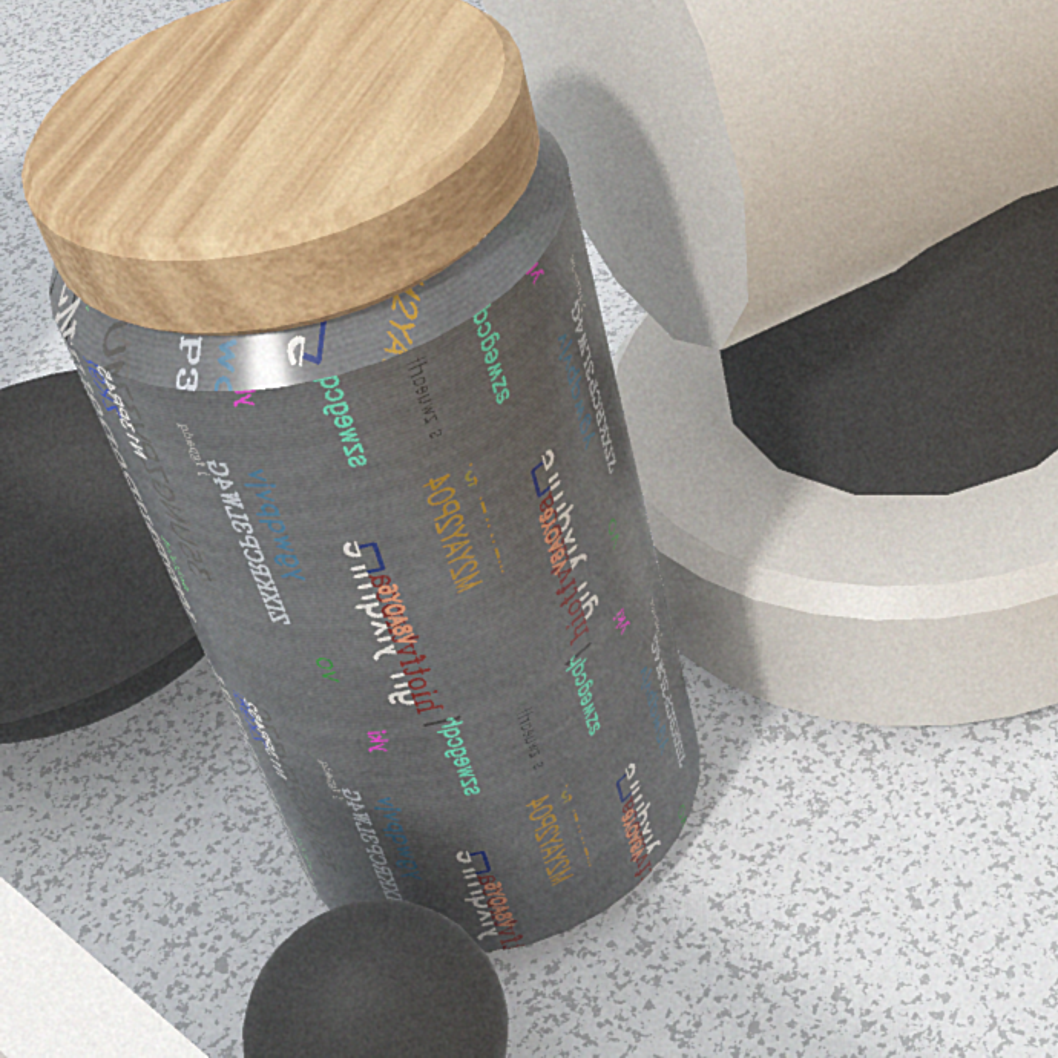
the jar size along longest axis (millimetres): 155
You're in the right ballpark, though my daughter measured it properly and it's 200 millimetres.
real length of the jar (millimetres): 200
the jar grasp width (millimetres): 90
